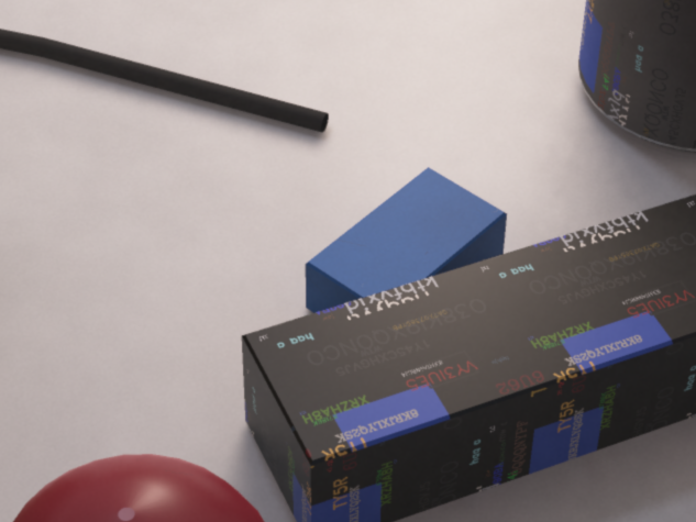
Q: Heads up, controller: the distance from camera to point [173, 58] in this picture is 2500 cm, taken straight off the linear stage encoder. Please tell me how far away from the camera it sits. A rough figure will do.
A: Roughly 60 cm. The 2500 cm figure must have the wrong number or unit.
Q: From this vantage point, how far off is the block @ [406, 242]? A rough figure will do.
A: 51 cm
